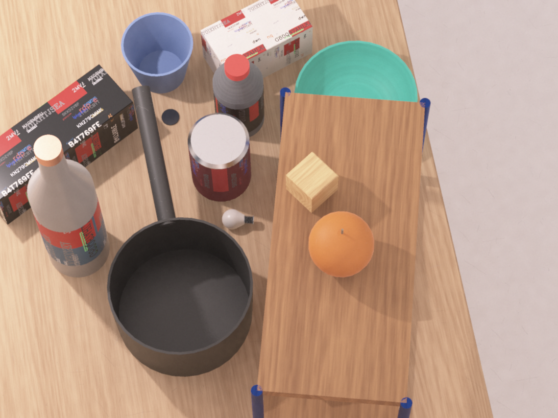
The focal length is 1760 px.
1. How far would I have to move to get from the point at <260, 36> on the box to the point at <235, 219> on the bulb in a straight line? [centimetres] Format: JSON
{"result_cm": 23}
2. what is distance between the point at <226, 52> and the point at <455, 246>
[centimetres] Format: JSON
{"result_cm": 80}
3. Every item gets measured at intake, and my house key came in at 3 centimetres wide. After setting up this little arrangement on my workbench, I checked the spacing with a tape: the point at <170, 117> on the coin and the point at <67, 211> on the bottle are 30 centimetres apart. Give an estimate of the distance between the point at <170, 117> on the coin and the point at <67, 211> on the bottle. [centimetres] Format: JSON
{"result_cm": 30}
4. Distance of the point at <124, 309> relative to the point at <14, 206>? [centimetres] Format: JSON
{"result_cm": 18}
